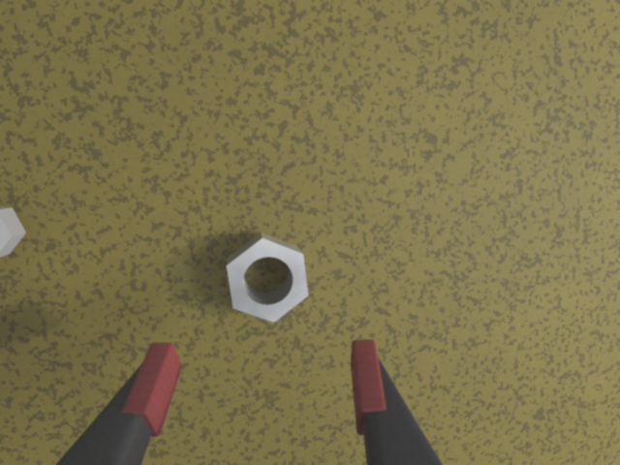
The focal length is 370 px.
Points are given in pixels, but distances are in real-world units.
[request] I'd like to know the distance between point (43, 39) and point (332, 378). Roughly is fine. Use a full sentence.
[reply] In the real scene, point (43, 39) and point (332, 378) are separated by 19 cm, point to point.
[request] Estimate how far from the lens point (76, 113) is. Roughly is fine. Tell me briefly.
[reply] The distance from the camera to point (76, 113) is 15 cm.
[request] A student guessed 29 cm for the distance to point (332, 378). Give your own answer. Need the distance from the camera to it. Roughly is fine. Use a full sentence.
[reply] Seen from the camera, point (332, 378) lies at a depth of 19 cm.
